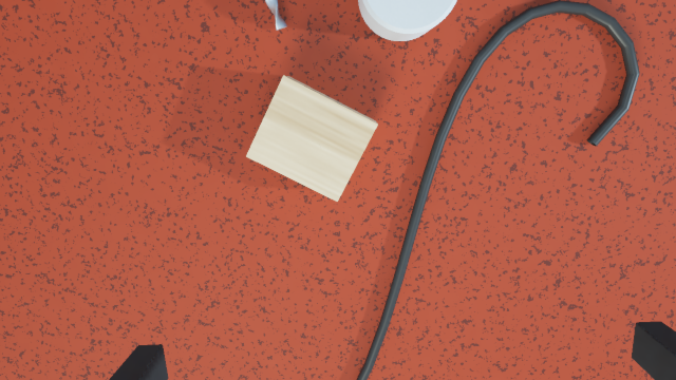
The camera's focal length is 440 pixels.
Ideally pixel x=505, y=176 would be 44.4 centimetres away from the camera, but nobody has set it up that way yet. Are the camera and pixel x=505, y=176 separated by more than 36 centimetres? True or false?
False.
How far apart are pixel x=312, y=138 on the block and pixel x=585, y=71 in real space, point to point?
It's about 12.1 centimetres.
